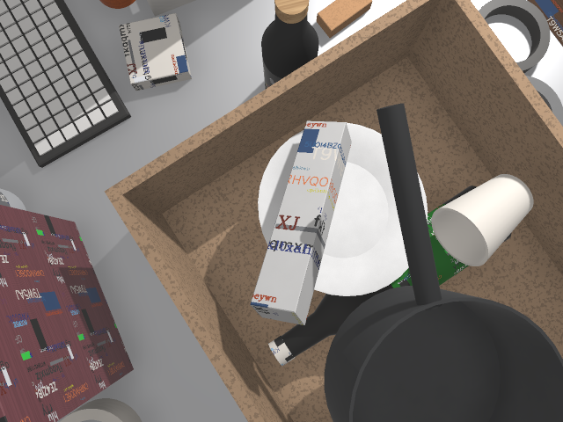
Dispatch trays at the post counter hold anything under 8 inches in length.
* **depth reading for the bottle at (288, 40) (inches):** 20
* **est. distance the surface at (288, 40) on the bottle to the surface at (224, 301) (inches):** 13
